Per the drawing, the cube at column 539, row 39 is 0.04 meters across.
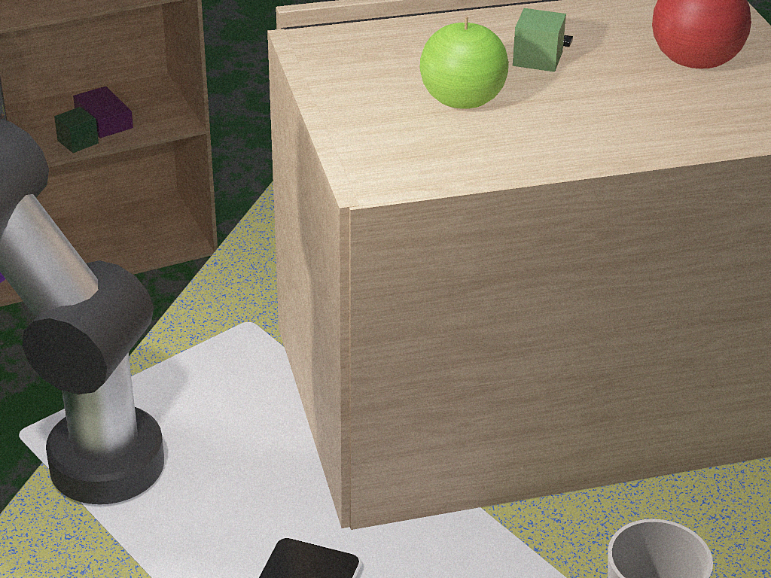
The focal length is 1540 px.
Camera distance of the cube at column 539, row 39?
Around 1.28 meters
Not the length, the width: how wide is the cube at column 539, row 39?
0.04 meters
